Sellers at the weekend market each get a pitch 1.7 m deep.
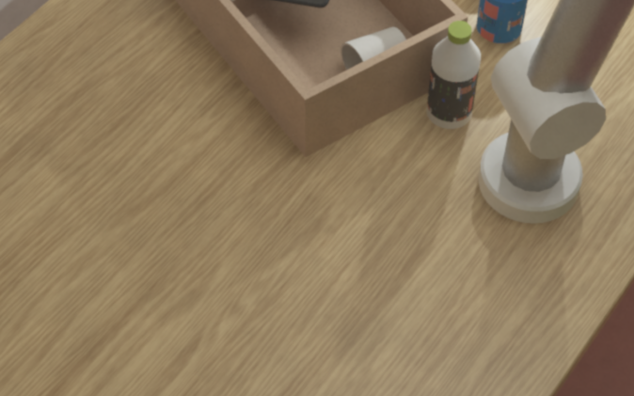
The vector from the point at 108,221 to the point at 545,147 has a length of 0.6 m.
